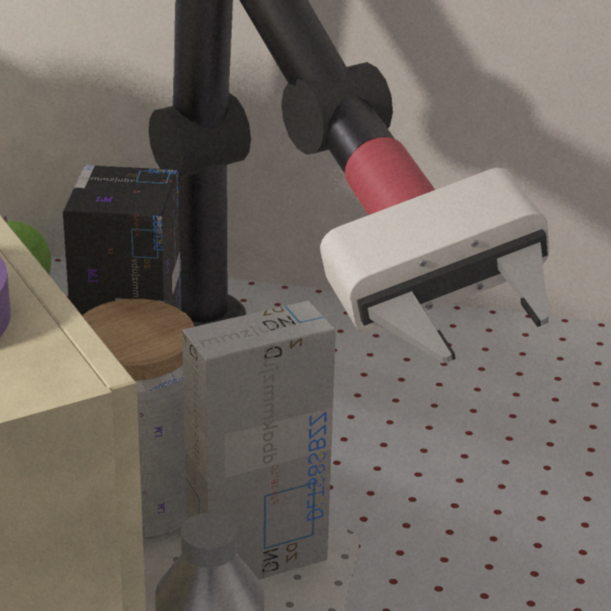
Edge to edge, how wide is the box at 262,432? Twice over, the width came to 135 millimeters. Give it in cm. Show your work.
Physical size ≈ 13.5 cm (as stated)
No estimate is needed, so the answer is 13.5 cm.
